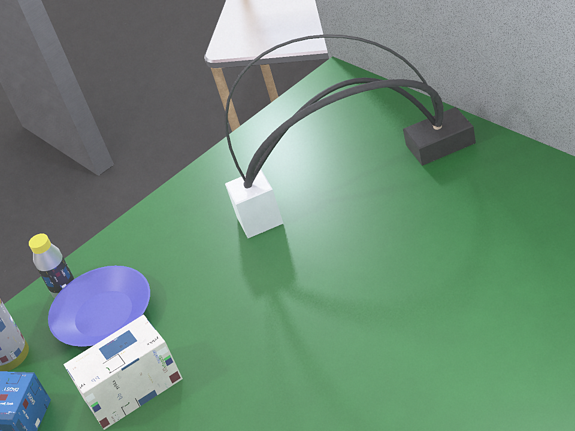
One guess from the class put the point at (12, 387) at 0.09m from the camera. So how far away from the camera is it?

1.44m.

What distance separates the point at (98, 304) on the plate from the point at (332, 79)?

0.6m.

